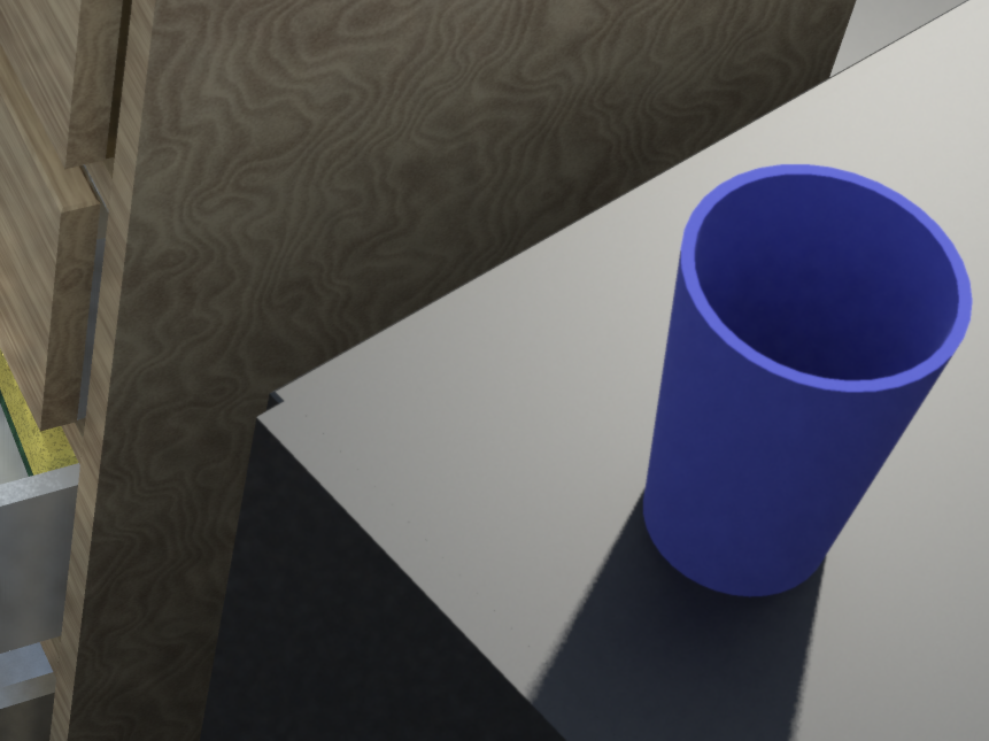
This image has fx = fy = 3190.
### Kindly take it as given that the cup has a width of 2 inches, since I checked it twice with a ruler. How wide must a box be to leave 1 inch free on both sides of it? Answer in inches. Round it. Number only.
4

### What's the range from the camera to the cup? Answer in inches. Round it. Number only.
25

